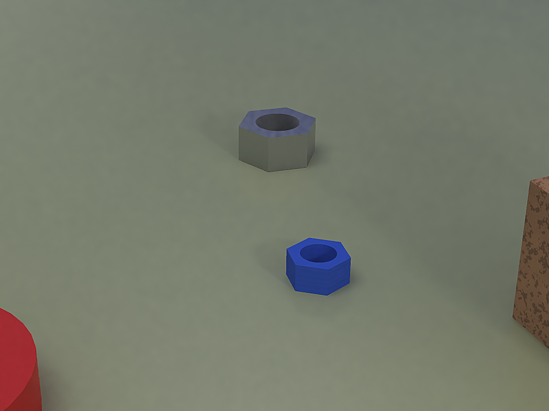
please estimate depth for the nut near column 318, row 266 Looks like 48.3 centimeters.
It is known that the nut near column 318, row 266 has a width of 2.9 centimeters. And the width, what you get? That's given as 2.9 centimeters.
